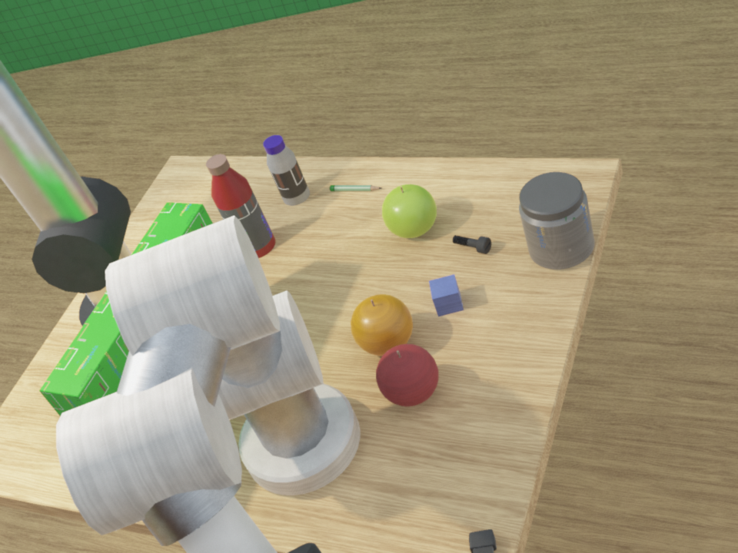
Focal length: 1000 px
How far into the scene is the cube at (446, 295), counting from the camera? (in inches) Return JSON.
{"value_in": 49.8}

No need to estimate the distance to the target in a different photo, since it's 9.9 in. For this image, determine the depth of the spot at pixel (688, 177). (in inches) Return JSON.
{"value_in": 101.6}

